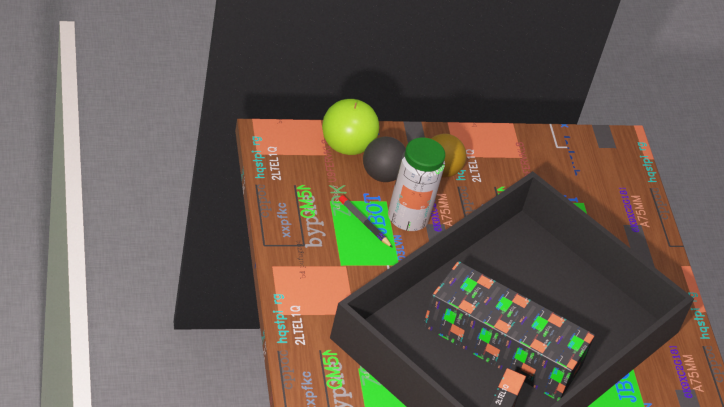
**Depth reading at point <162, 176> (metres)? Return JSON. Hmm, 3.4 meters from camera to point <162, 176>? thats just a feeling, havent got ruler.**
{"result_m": 3.63}

